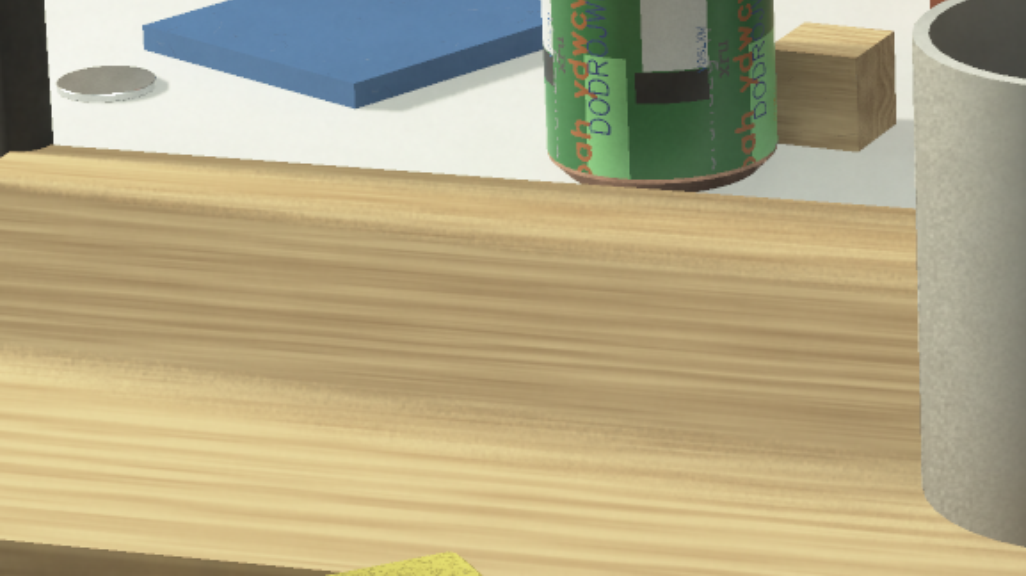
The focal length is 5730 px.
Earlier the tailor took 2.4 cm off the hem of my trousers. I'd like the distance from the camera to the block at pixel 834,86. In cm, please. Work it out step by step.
Real size ≈ 2.9 cm
Edge pixels: (776, 87), (895, 87)
Apparent size = 895 − 776 = 119 px
Distance = focal length × real size / apparent size = 5730 × 2.9 / 119 = 139.6 cm
